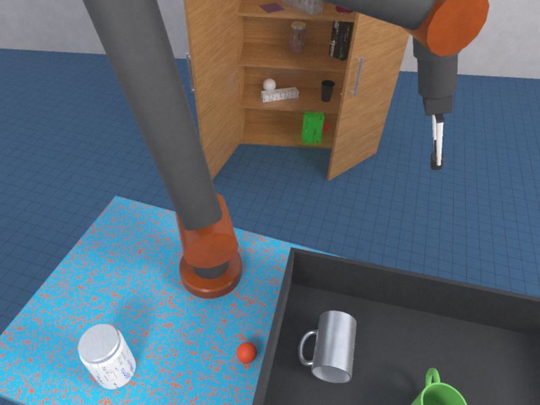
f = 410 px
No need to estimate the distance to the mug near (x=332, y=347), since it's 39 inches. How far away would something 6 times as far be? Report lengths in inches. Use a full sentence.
It works out to 234 inches.
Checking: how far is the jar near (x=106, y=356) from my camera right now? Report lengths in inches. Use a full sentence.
Seen from the camera, the jar near (x=106, y=356) lies at a depth of 35.2 inches.
